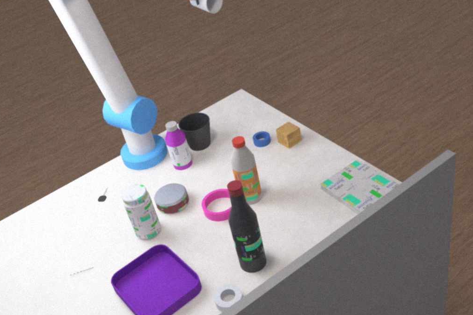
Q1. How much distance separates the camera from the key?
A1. 154.7 cm

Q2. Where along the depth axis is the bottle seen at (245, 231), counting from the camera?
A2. 117.5 cm

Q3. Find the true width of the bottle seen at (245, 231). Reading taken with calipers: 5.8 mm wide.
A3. I think there's been a mix-up: it looks like 5.8 cm, not 5.8 mm.

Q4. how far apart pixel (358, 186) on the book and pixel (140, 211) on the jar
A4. 52 cm

